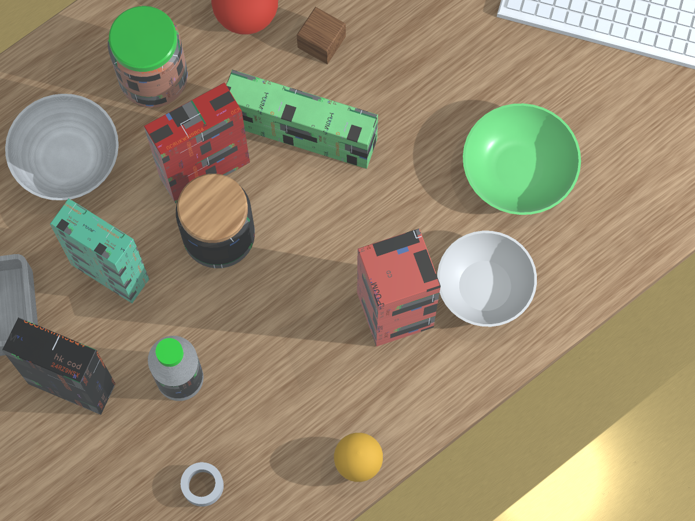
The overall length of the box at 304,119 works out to 0.18 m.
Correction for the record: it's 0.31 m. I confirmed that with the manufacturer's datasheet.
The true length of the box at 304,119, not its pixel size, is 0.31 m.
